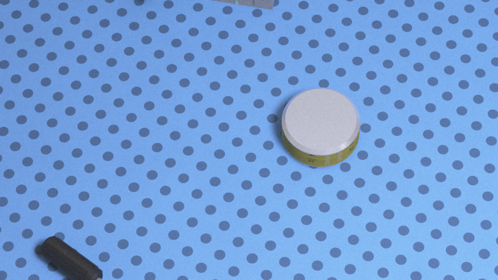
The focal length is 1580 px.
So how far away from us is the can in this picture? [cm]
169
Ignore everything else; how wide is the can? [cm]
8
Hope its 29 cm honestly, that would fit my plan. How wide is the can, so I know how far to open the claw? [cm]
8
